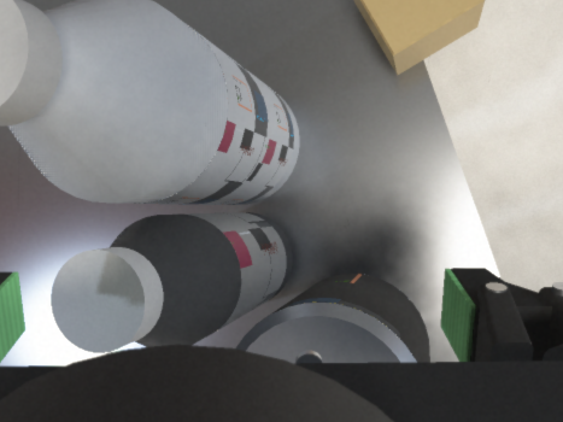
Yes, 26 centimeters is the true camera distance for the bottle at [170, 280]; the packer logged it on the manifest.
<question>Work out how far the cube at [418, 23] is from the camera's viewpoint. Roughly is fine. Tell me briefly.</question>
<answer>It's 36 centimeters away.</answer>
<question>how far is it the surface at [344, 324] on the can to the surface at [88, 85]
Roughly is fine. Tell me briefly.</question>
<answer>Straight line: 15 centimeters.</answer>
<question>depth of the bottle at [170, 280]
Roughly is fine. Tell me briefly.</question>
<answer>The camera is 26 centimeters from the bottle at [170, 280].</answer>
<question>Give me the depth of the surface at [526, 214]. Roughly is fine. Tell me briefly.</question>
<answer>40 centimeters.</answer>
